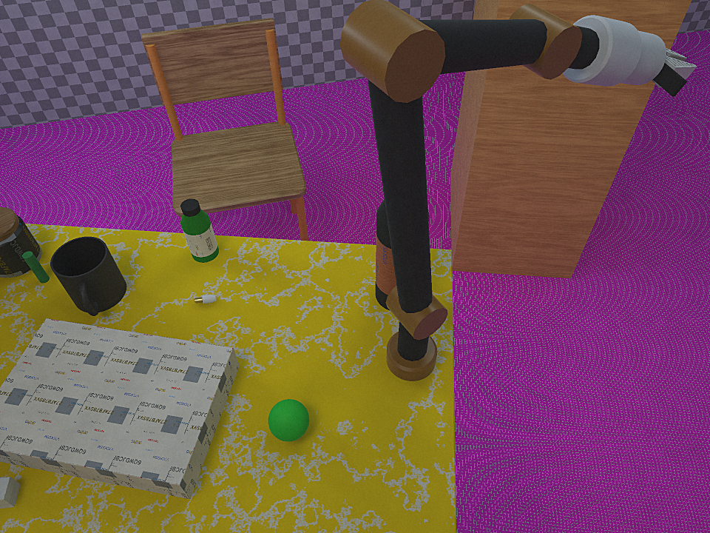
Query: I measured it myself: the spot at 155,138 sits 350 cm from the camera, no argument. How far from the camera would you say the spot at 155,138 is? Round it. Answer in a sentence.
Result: The distance between the lens and the spot at 155,138 is 350 cm.
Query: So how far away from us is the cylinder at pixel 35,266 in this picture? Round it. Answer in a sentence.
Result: Measured from the camera, the cylinder at pixel 35,266 is 118 cm away.
